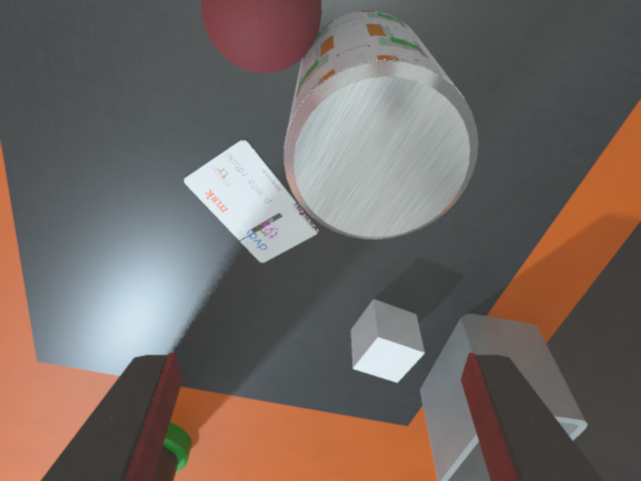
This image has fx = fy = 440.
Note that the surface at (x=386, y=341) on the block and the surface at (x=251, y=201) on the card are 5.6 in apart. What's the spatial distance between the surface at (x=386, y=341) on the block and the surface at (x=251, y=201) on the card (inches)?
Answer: 5.6 in
